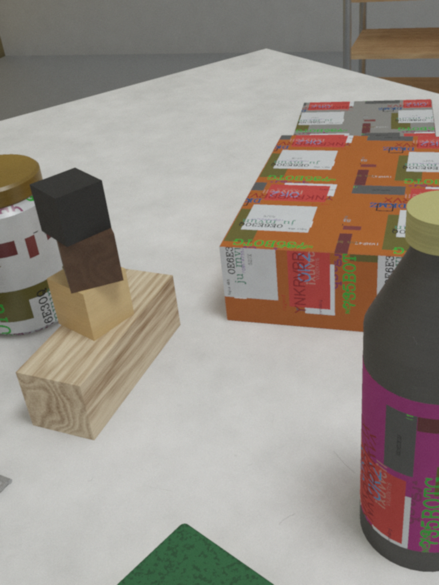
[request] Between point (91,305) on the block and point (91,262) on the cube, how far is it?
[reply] About 2.9 cm
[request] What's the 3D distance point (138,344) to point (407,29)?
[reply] About 175.4 cm
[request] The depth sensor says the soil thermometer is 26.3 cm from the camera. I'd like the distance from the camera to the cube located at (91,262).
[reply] About 42.7 cm
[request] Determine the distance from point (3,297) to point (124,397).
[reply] About 12.8 cm
